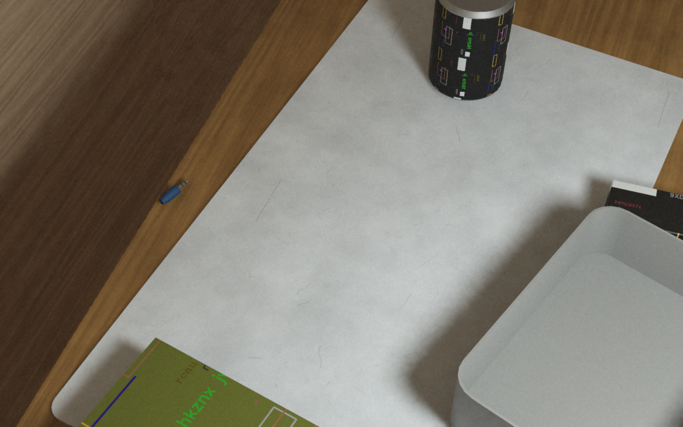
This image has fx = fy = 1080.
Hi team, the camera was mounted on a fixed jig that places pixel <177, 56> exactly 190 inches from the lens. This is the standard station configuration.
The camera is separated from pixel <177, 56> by 190 inches.
